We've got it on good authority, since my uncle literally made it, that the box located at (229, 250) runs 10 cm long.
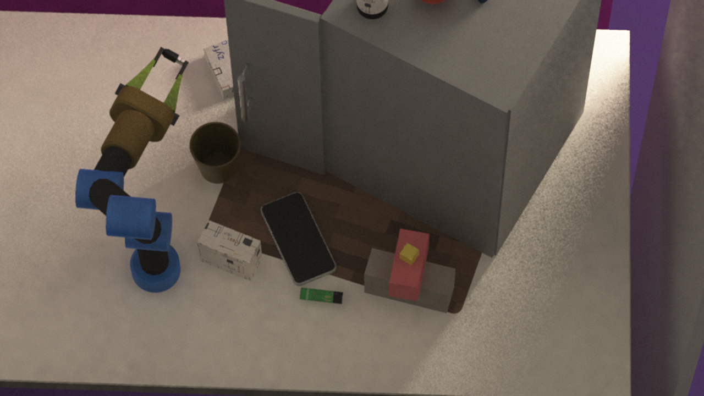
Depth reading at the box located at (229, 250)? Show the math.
Actual size ≈ 10.0 cm (as stated)
Edges: (199, 238), (259, 262)
Size in the image = √((259 − 199)² + (262 − 238)²) = 65 px
Focal length ≈ 2660 px
Depth = focal length × actual size ÷ size in the image = 2660 × 10.0 ÷ 65 = 409.2 cm
